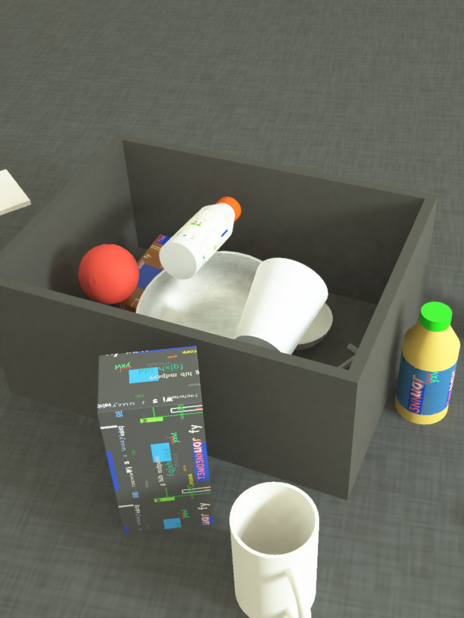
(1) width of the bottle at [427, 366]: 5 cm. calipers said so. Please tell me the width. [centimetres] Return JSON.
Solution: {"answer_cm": 5}
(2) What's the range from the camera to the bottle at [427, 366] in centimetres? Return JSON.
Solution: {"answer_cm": 75.5}
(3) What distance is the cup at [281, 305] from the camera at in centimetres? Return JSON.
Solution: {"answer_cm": 72}
